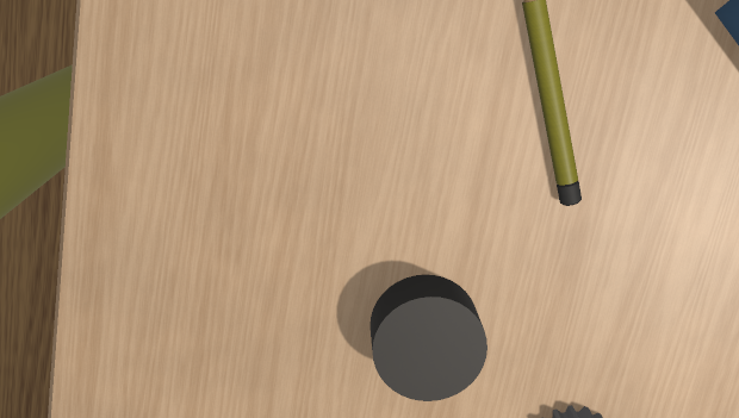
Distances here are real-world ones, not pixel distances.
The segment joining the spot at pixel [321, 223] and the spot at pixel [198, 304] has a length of 64 millimeters.
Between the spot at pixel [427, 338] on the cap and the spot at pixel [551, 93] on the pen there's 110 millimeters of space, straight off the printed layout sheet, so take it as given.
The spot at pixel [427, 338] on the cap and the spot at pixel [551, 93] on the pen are 110 millimeters apart.
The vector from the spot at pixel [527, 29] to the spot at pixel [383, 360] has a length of 144 millimeters.
